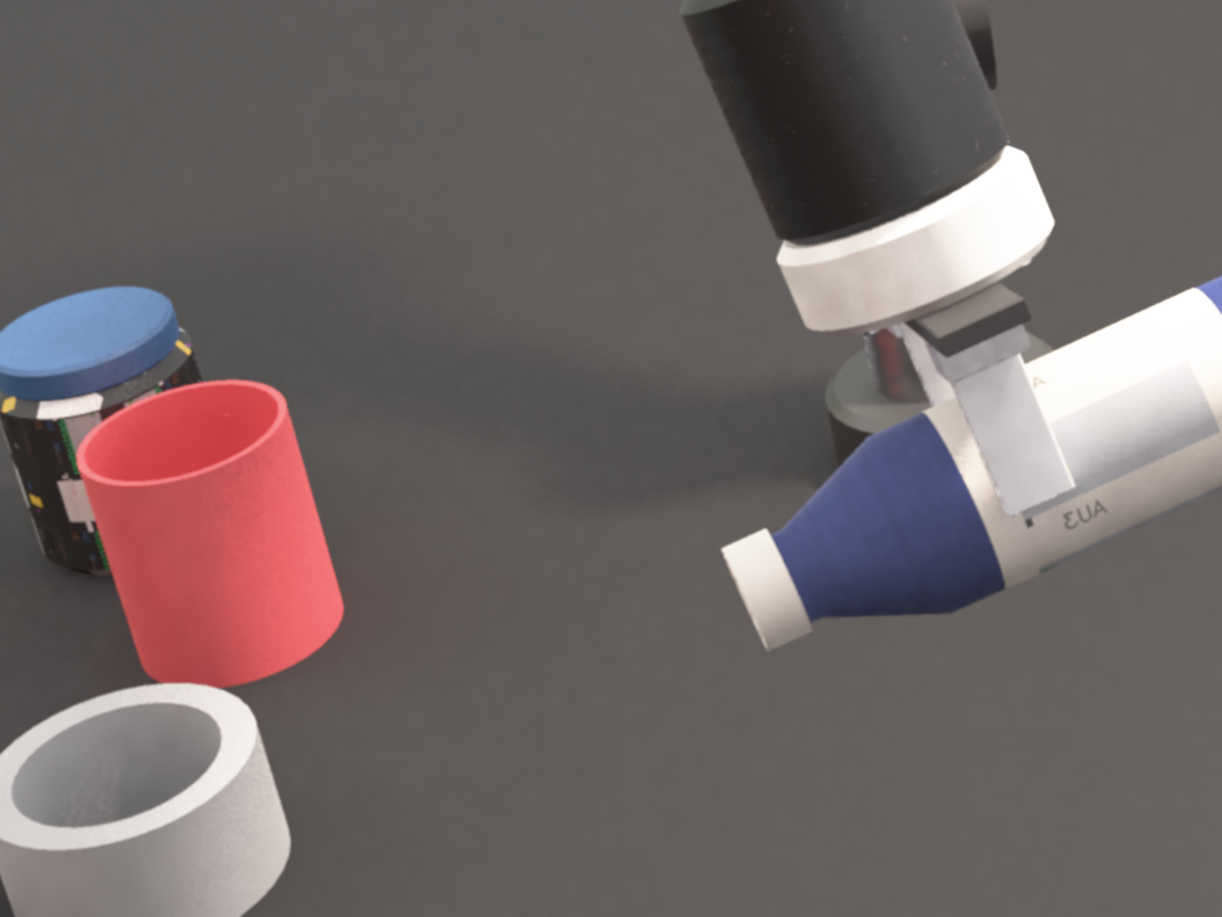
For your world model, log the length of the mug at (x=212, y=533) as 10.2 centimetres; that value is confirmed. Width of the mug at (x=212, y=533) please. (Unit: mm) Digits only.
67
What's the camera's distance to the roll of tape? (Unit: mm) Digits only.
897
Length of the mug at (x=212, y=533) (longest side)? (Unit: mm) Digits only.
102
